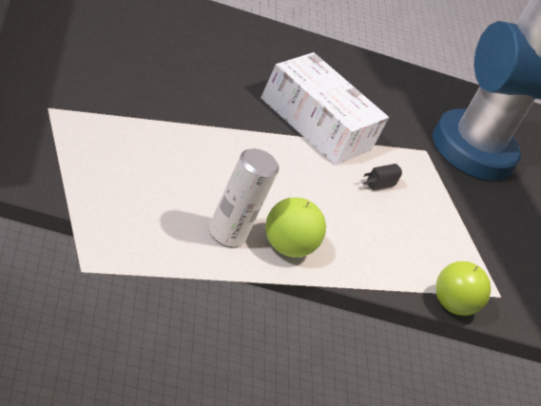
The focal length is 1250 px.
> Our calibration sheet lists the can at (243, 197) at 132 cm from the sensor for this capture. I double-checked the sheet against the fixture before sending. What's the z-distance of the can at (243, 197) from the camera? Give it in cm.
132 cm
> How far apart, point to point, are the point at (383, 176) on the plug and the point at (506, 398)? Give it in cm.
85 cm
